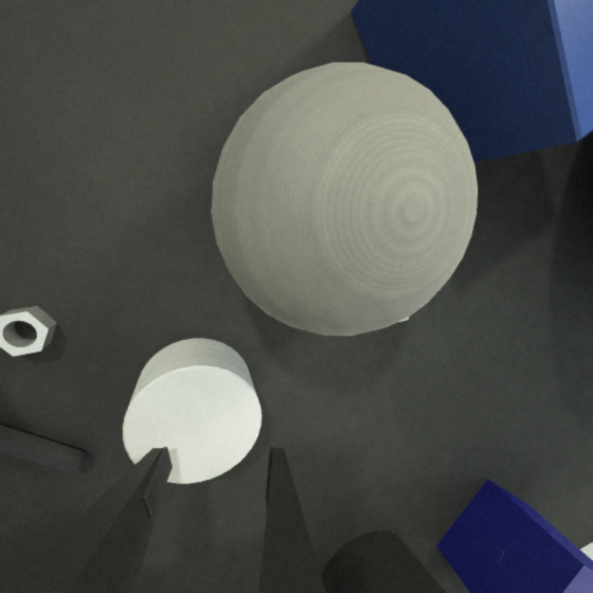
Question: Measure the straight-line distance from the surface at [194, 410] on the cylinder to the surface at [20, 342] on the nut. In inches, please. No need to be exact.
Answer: Approximately 2 inches

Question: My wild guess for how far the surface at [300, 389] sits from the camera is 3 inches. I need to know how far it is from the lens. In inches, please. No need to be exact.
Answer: Approximately 5 inches

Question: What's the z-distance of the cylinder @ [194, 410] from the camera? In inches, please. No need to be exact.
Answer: Approximately 4 inches

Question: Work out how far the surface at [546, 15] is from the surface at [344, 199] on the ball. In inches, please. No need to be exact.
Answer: Approximately 2 inches

